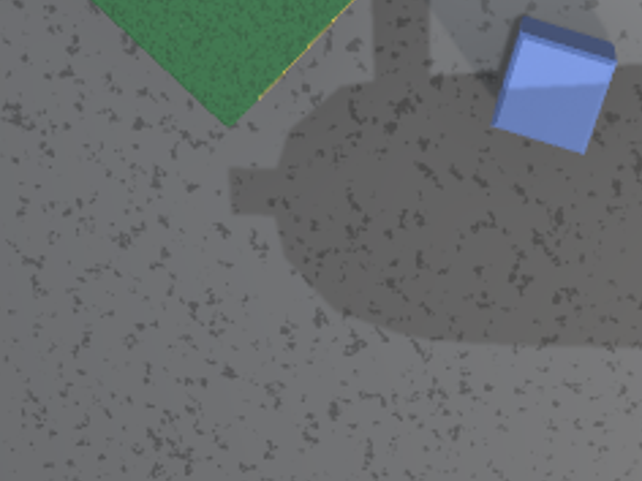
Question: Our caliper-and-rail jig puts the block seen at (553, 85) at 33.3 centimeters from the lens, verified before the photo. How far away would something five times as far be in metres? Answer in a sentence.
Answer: That comes to 1.665 meters.

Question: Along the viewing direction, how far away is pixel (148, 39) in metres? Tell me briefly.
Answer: 0.347 meters from the camera.

